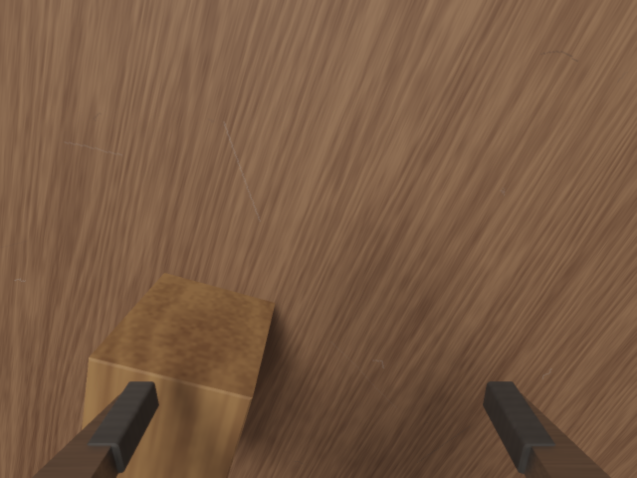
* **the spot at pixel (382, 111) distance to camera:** 160mm
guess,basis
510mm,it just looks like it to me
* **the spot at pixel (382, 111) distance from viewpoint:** 160mm
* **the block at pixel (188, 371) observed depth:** 135mm
